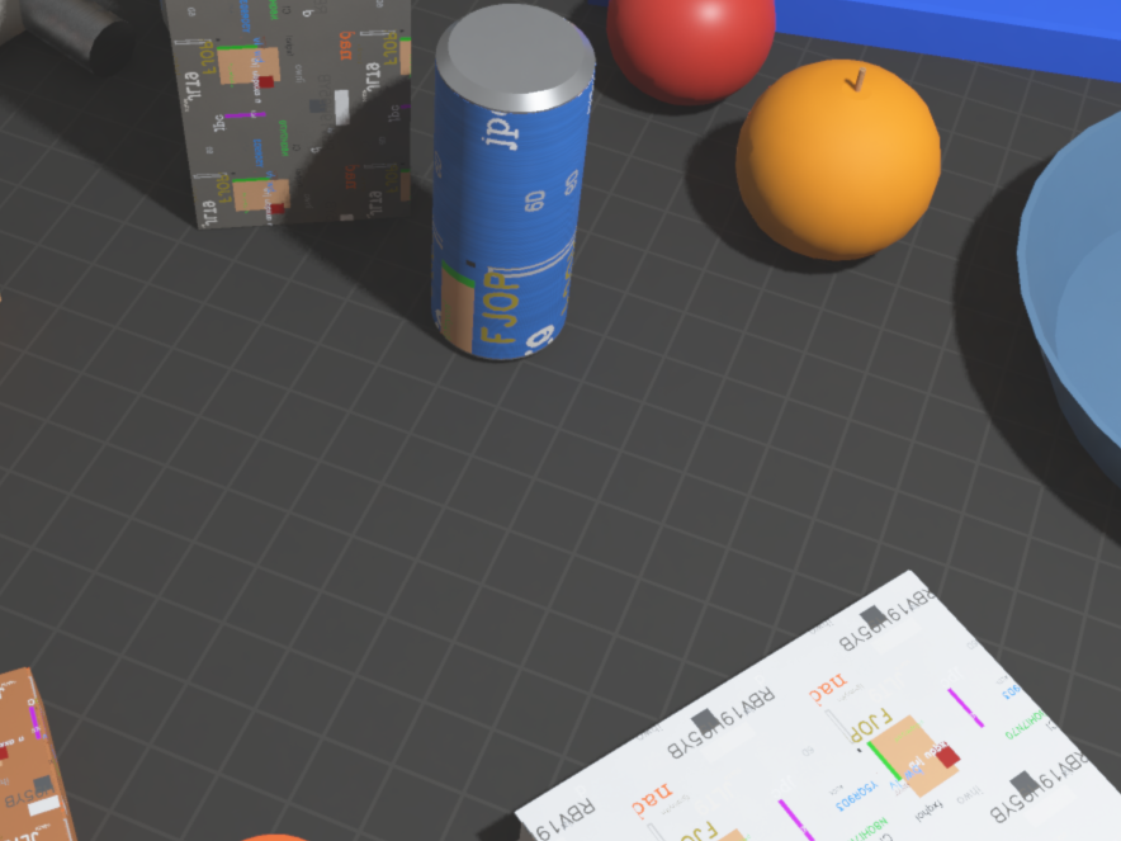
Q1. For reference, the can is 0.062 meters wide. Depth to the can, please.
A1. ~0.677 meters.

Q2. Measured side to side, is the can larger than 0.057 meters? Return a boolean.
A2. True

